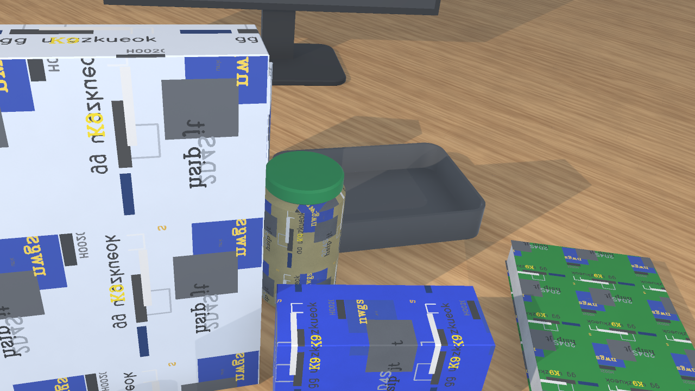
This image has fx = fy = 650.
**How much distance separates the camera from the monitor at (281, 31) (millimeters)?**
1112

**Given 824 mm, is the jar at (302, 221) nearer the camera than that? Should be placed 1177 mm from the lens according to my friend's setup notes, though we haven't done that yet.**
yes

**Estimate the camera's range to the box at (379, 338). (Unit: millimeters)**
483

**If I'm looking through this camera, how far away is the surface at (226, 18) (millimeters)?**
1317

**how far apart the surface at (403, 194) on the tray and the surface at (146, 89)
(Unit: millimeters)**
483

